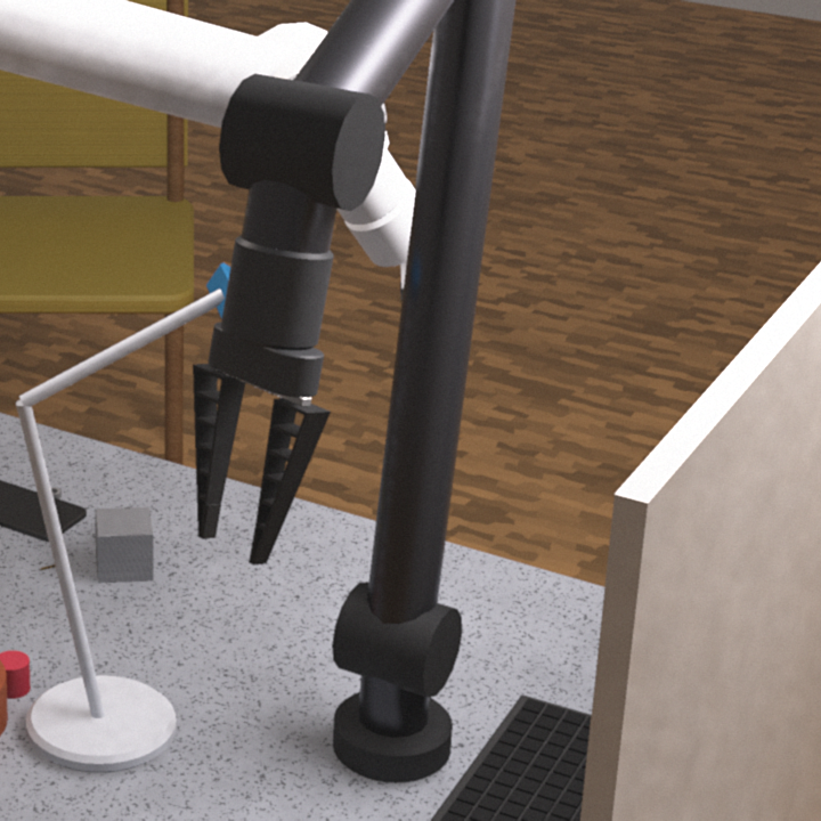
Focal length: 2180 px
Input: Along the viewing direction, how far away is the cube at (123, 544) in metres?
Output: 2.15 m.
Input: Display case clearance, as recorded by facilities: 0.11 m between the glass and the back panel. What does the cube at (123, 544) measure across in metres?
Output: 0.06 m.
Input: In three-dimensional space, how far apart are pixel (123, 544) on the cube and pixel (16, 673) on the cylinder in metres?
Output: 0.22 m.
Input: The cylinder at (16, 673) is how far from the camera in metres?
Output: 1.98 m.
